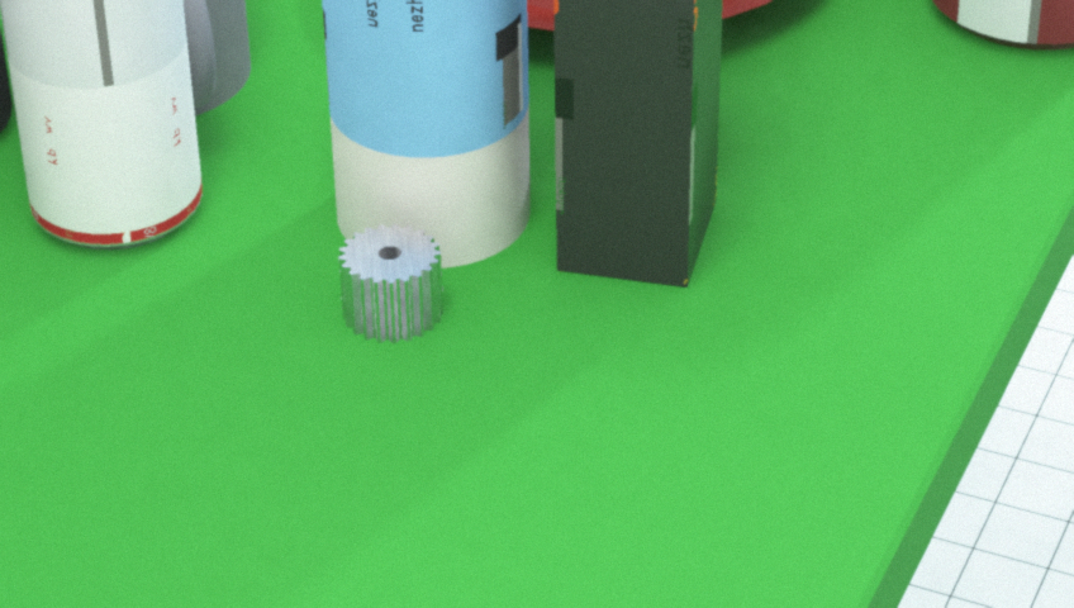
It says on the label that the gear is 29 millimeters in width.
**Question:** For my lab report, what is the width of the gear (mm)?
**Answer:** 29 millimeters wide.

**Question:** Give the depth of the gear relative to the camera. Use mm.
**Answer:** That's 773 millimeters.

